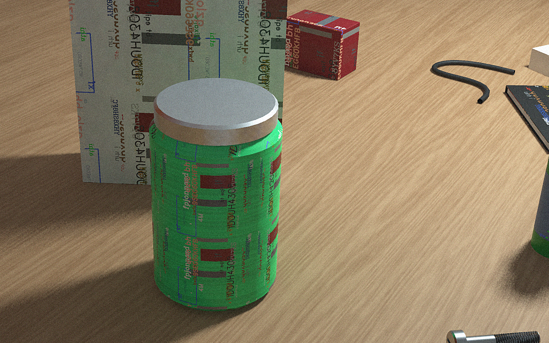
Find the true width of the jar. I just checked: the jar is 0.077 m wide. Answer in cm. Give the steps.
Actual span ≈ 7.7 cm (as stated)
No estimate is needed, so the answer is 7.7 cm.
